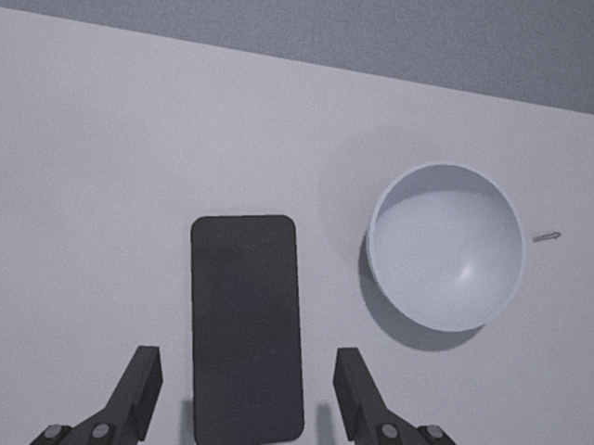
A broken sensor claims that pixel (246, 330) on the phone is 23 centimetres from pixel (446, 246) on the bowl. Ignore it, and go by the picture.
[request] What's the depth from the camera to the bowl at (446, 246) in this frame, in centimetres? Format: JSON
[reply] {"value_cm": 26.9}
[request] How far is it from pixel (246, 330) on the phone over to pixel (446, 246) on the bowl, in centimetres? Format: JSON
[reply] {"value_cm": 16.8}
